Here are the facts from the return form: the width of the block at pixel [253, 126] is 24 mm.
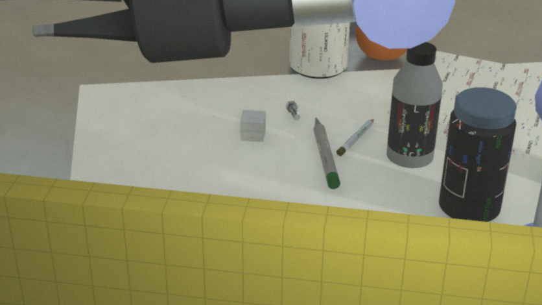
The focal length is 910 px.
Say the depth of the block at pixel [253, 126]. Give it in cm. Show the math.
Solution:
Physical size ≈ 2.4 cm (your figure)
Edges: (240, 125), (265, 126)
Size in pixels = √((265 − 240)² + (126 − 125)²) = 25 px
Distance = focal length × physical size / size in pixels = 910 × 2.4 / 25 = 87.4 cm
